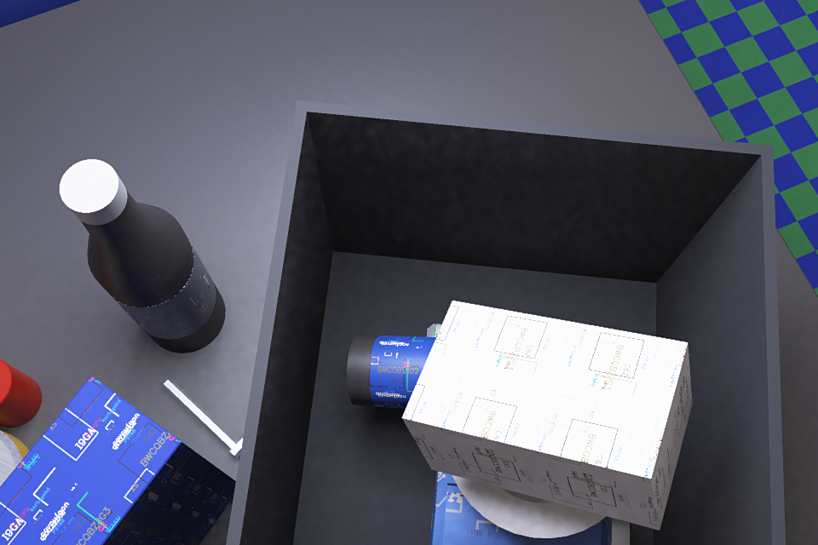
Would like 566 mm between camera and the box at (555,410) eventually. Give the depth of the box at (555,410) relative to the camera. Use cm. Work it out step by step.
Actual size ≈ 13.6 cm
Opposite edges: (422, 371), (682, 438)
Size in the image = √((682 - 422)² + (438 - 371)²) = 268 px
Focal length ≈ 930 px
Distance = focal length × actual size / size in the image = 930 × 13.6 / 268 = 47.2 cm
